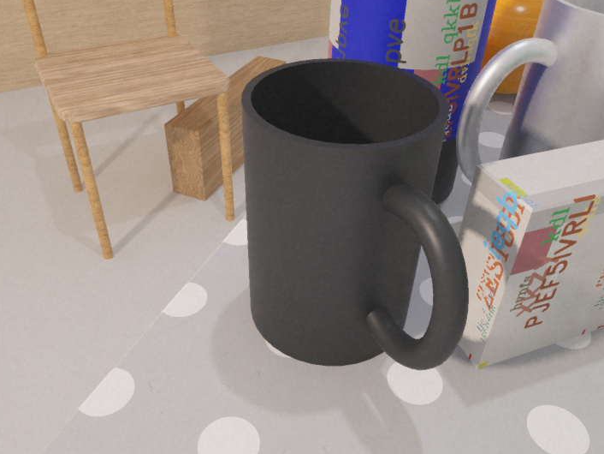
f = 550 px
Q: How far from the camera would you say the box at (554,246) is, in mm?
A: 181 mm
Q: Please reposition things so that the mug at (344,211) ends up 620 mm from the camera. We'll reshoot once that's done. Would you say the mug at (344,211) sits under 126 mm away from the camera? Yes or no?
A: No
